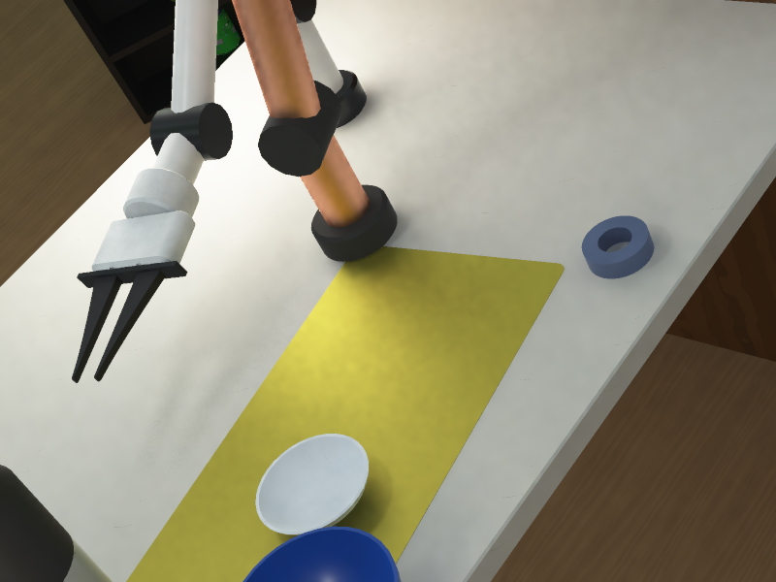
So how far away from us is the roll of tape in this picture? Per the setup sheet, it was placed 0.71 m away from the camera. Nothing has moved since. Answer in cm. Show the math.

Depth = 71.0 cm, as given
So the depth is 71.0 cm.
